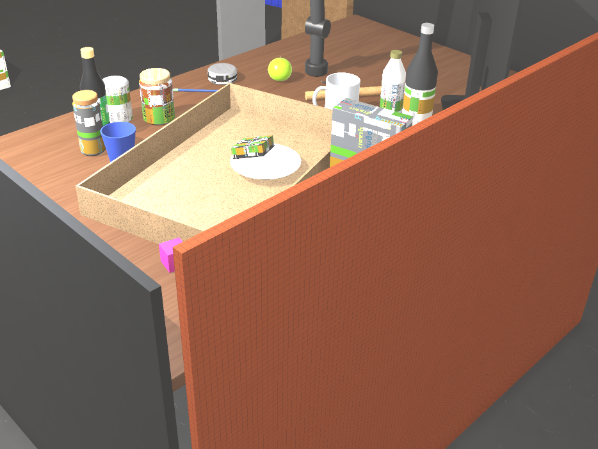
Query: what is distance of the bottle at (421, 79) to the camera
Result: 1827 mm.
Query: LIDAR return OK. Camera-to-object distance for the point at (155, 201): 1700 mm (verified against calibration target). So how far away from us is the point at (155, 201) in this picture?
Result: 1700 mm.
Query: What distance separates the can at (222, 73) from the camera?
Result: 2193 mm.
